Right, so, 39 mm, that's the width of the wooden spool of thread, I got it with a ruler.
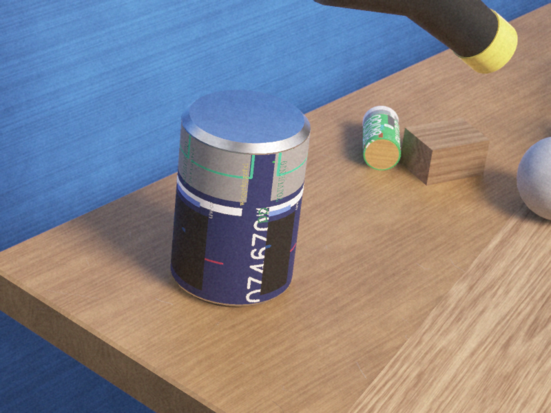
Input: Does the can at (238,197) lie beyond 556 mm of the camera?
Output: Yes.
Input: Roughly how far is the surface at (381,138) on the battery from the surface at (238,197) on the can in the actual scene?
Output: ~218 mm.
